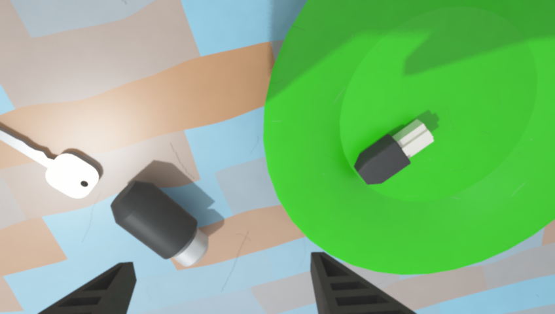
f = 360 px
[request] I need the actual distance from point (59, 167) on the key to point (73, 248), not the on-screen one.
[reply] 5.1 centimeters
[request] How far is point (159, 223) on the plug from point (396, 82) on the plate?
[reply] 12.9 centimeters
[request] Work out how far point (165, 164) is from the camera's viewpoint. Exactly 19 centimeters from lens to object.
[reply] 19 centimeters
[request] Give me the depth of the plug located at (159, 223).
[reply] 17.6 centimeters
